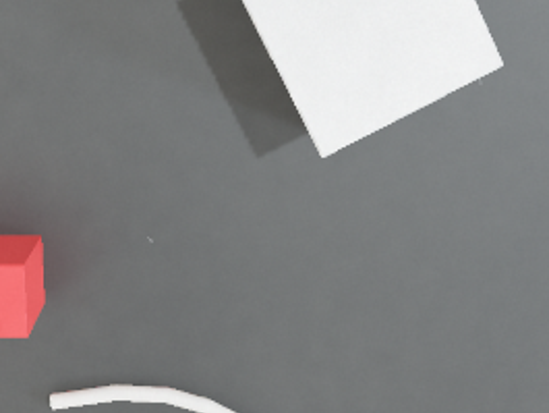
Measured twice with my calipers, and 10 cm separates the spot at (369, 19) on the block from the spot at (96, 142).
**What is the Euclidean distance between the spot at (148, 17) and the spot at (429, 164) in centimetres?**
10

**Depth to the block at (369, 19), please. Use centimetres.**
31

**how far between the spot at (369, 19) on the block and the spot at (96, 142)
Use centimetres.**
10

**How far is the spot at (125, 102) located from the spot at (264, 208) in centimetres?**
6

